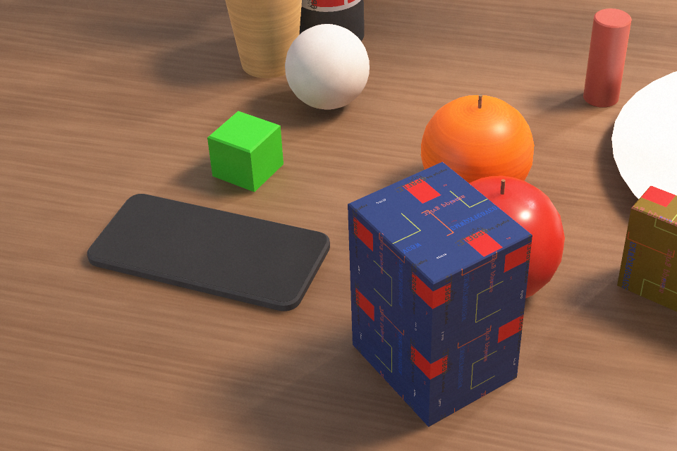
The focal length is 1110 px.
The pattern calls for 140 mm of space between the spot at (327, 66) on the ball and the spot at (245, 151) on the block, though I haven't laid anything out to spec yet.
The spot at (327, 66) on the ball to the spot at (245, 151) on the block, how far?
104 mm
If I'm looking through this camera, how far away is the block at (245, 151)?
789 mm
